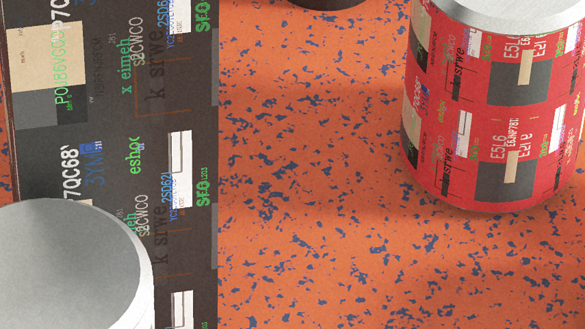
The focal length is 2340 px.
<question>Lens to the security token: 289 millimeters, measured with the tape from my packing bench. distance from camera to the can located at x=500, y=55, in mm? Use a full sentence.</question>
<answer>The range from the camera to the can located at x=500, y=55 is 879 millimeters.</answer>
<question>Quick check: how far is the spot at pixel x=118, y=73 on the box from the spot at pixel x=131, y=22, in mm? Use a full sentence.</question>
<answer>The direct distance between the spot at pixel x=118, y=73 on the box and the spot at pixel x=131, y=22 works out to 24 millimeters.</answer>
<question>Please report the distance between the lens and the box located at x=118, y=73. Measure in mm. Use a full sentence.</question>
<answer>The box located at x=118, y=73 sits 779 millimeters from the camera.</answer>
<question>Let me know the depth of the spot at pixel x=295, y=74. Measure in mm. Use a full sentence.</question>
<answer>Measured from the camera, the spot at pixel x=295, y=74 is 1002 millimeters away.</answer>
